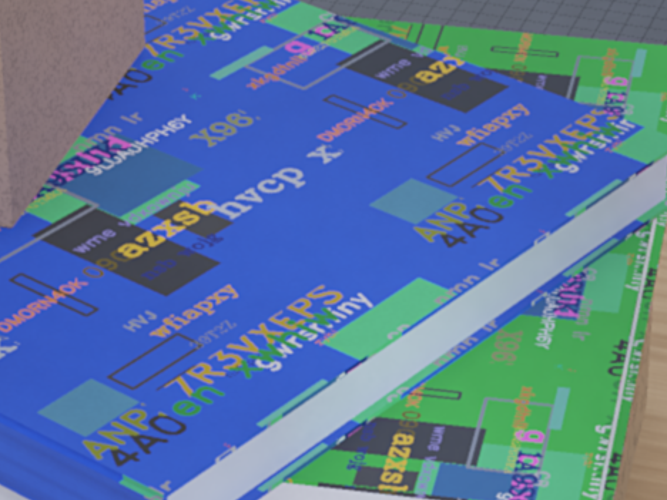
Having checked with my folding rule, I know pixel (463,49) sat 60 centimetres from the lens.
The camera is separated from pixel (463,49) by 60 centimetres.
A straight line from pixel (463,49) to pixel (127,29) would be 8.1 centimetres long.
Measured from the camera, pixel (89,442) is 45.3 centimetres away.
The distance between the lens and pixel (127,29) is 55.6 centimetres.
